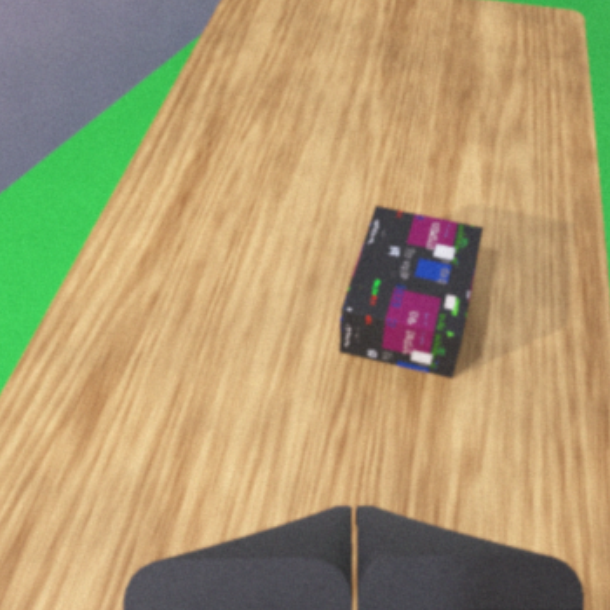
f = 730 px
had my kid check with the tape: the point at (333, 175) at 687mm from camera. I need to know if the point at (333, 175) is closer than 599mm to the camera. no
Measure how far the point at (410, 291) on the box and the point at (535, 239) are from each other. 172mm
